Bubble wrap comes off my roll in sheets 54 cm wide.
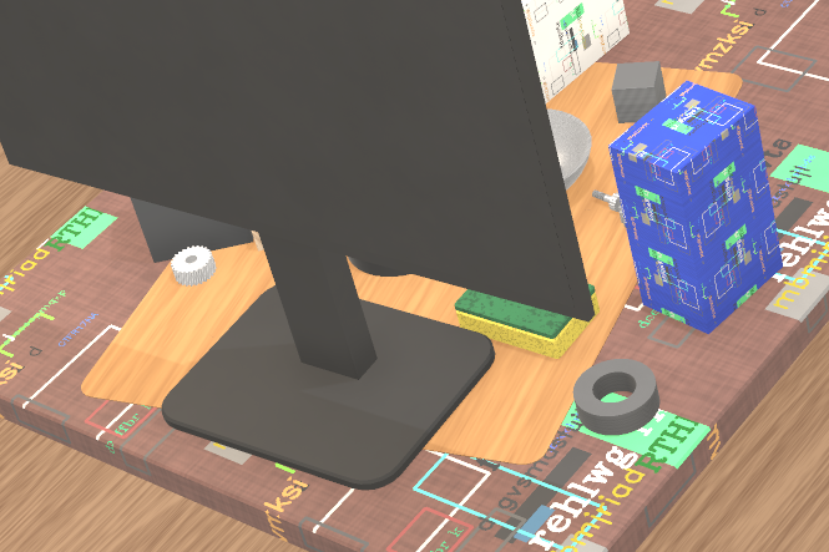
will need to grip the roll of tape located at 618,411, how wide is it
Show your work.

Distance: about 181.9 cm
Edges: (576, 407), (656, 387)
Apparent size = sqrt((656 - 576)^2 + (407 - 387)^2) = 82 px
Focal length: about 2550 px
True size = distance * apparent size / focal length = 181.9 * 82 / 2550 = 5.8 cm
